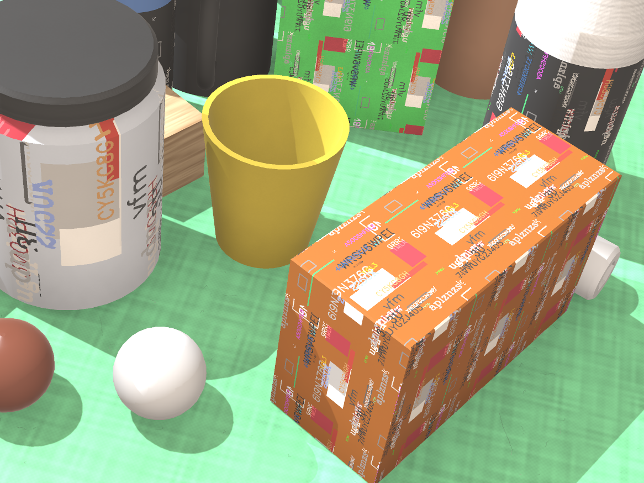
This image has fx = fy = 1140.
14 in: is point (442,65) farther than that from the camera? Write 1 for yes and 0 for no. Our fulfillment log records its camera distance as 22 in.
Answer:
1
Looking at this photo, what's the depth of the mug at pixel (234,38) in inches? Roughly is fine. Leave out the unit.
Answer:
20
